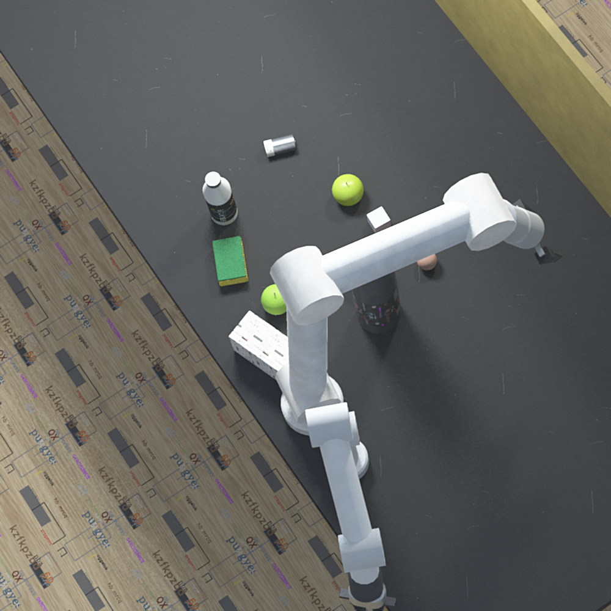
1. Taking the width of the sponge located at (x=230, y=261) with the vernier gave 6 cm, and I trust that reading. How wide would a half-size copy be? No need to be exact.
3 cm
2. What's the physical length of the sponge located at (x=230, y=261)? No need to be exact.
Approx. 10 cm
